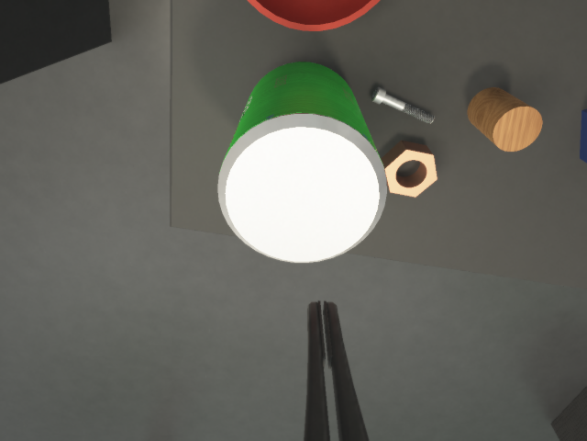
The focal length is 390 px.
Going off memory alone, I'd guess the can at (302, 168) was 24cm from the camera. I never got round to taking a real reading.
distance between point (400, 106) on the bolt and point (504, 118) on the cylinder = 6.1cm.
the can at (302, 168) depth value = 15.9cm.
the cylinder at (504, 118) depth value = 21.7cm.
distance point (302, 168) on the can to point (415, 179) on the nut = 14.1cm.
